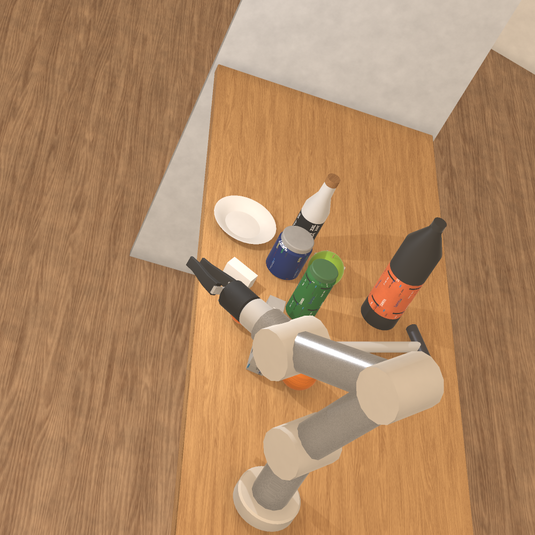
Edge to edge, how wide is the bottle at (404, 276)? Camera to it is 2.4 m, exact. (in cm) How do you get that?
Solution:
Distance from the camera = 240.0 cm, as given
Edges: (390, 261), (423, 283)
Span in pixels = sqrt((423 - 390)^2 + (283 - 261)^2) = 40 px
Focal length ≈ 1270 px
True span = distance from the camera * span in pixels / focal length = 240.0 * 40 / 1270 = 7.6 cm
